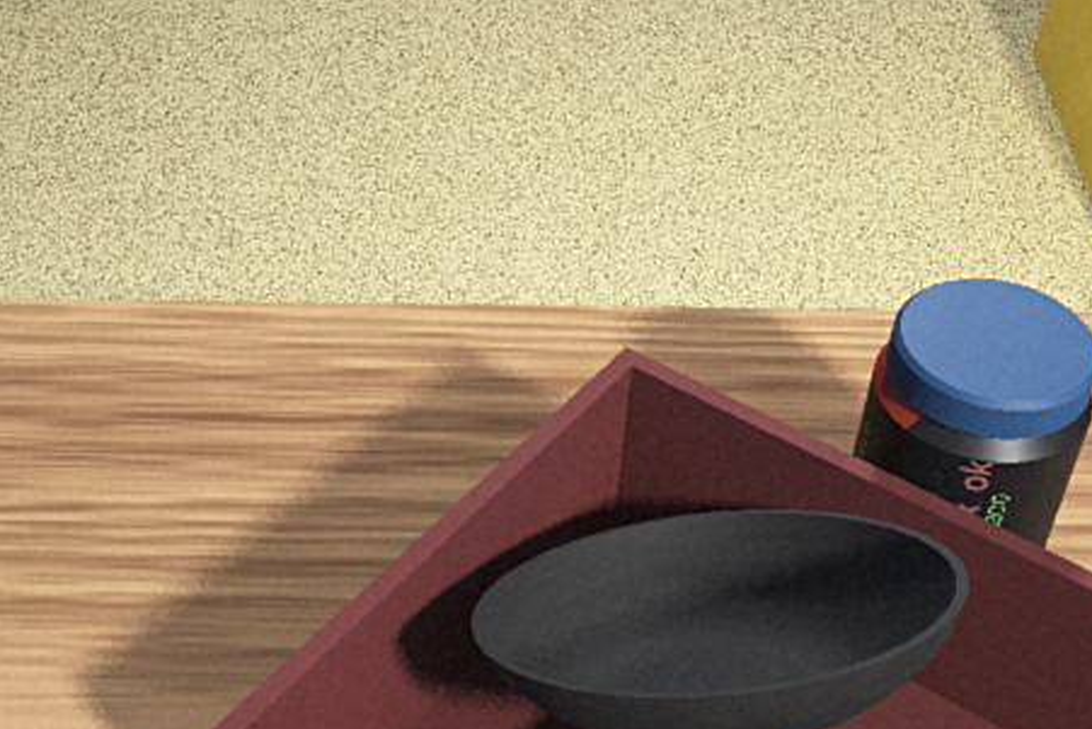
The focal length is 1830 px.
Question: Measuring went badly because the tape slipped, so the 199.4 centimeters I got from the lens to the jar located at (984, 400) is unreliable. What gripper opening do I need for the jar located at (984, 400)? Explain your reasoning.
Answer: Depth ≈ 56.1 cm
Edges: (876, 357), (1085, 435)
Apparent size = √((1085 - 876)² + (435 - 357)²) = 223 px
Real size = depth × apparent size / focal length = 56.1 × 223 / 1830 = 6.8 cm
